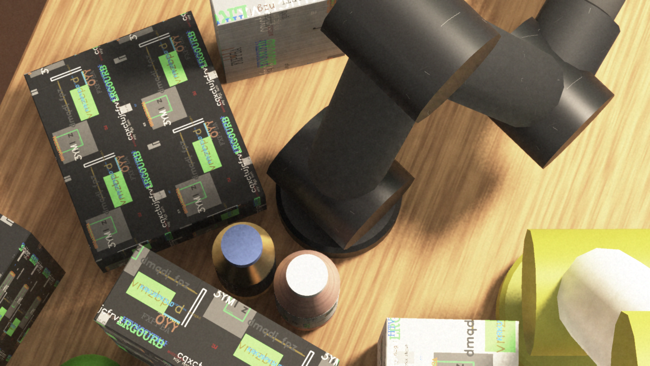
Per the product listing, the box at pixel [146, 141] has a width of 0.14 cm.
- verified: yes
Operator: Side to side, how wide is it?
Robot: 0.14 cm can't be right. It looks like about 0.14 meters.
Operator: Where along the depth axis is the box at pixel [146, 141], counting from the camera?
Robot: I'd estimate 1.48 meters.
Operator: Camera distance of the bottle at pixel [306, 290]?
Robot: 1.38 meters or so.
